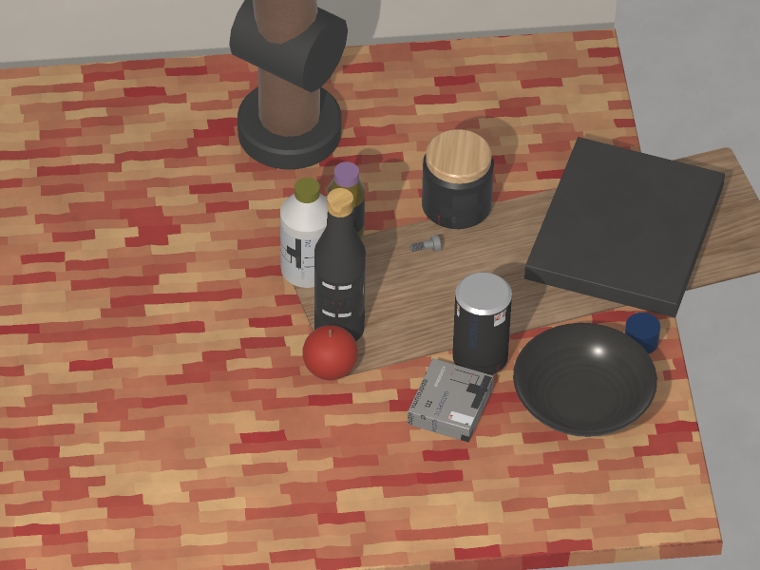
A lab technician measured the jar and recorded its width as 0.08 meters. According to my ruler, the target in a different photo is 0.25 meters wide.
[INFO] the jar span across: 0.08 meters
